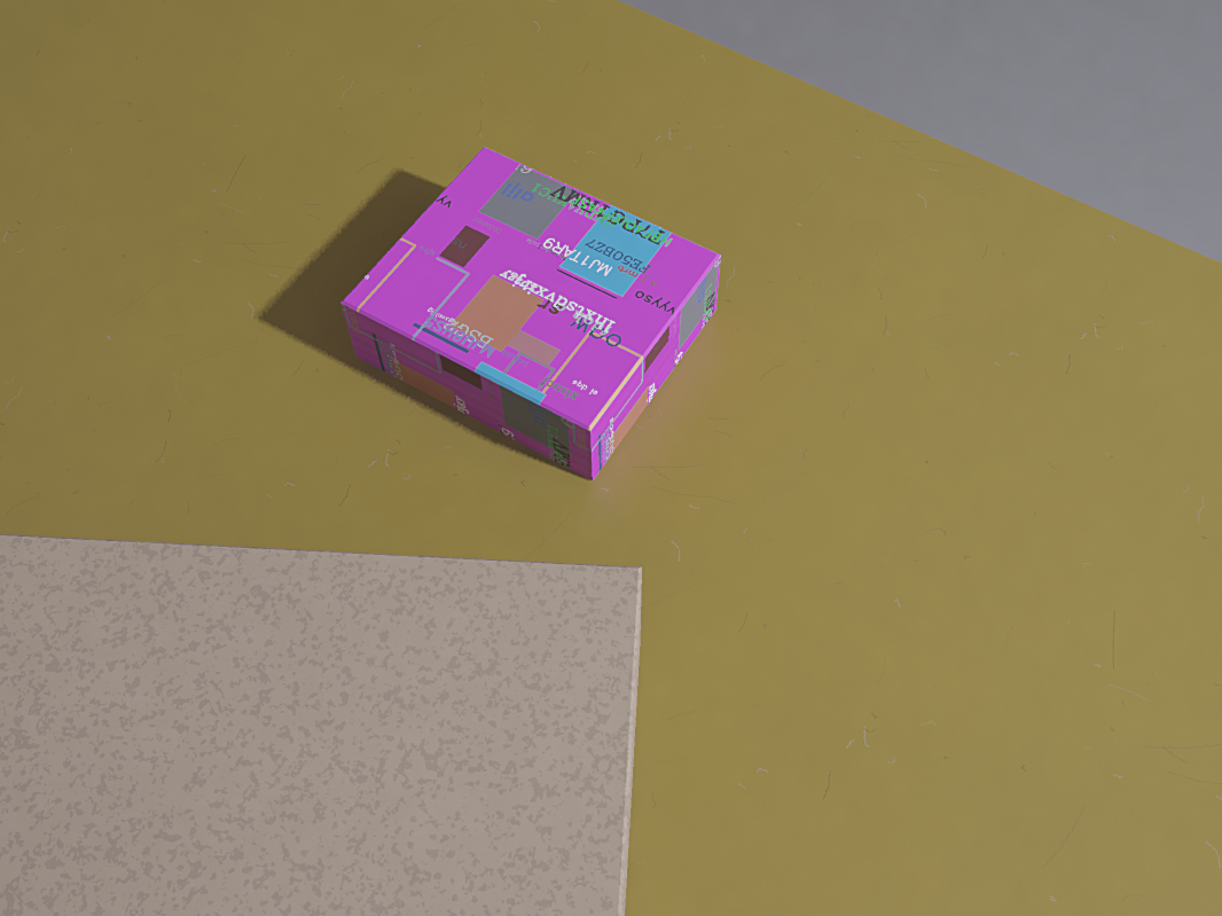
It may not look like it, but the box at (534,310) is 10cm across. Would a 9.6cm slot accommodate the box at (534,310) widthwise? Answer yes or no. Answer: No
